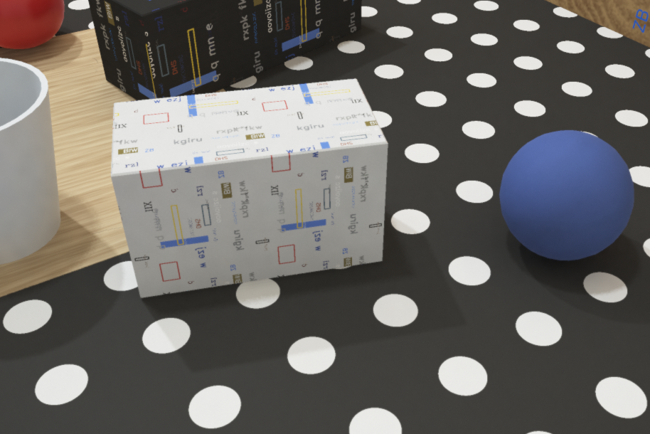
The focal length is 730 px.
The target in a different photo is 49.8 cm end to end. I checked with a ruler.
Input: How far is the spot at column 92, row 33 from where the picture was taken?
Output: Around 59.4 cm
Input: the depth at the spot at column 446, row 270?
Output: Around 37.6 cm
